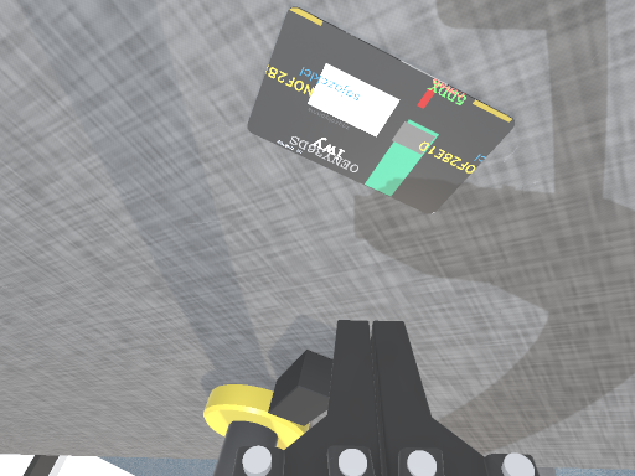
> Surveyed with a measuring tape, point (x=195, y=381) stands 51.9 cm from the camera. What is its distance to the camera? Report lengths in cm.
51.9 centimeters from the camera.
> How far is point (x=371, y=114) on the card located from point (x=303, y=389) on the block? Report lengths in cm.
25.4 centimeters
